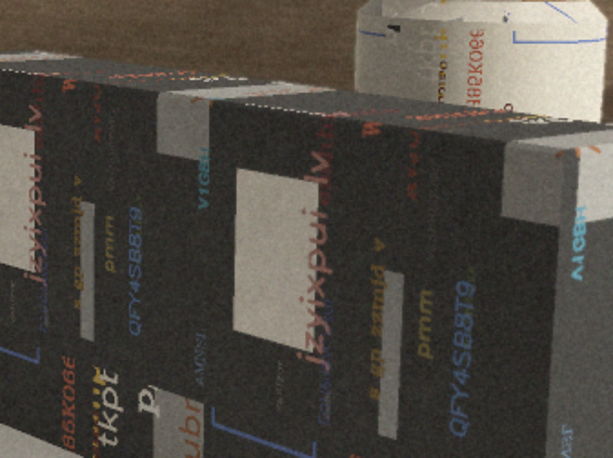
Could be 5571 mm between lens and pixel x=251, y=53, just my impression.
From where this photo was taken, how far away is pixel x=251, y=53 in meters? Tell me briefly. 3.359 m from the camera.
